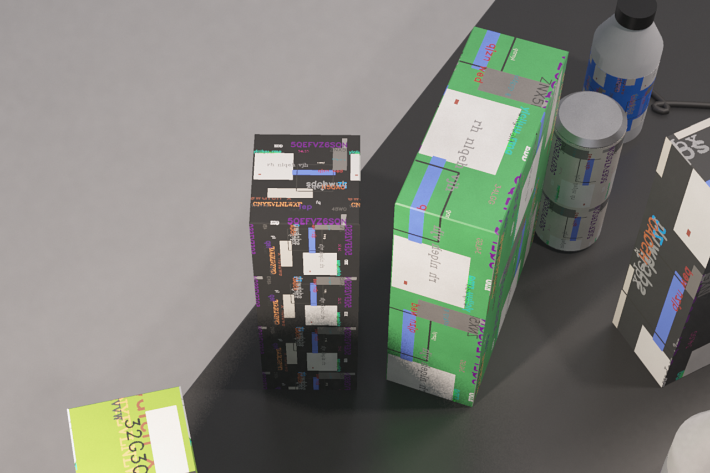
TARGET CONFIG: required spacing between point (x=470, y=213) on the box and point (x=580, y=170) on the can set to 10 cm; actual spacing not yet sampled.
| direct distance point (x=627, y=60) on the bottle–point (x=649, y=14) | 4 cm. |
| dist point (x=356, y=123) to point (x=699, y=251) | 119 cm. |
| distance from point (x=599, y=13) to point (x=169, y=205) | 87 cm. |
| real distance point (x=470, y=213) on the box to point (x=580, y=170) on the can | 19 cm. |
